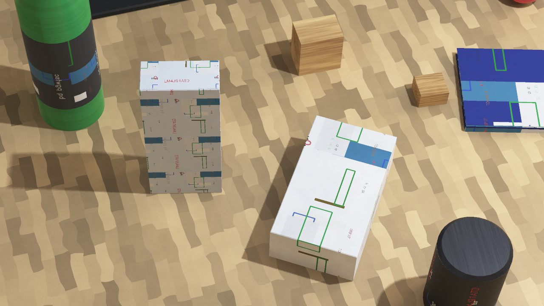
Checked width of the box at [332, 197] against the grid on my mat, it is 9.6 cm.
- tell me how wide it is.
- 9.6 cm.
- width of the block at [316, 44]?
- Approximately 6.6 cm.
